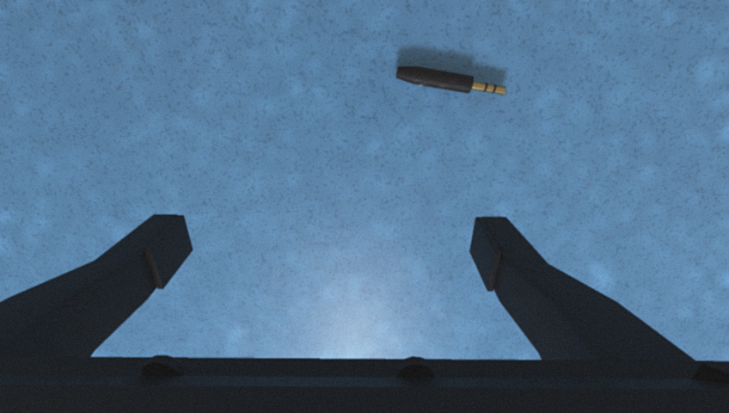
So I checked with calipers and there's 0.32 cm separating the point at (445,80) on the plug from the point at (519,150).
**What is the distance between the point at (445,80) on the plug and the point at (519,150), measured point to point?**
Roughly 4.8 cm. The 0.32 cm figure must have the wrong number or unit.

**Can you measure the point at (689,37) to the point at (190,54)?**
It comes to 19 cm.

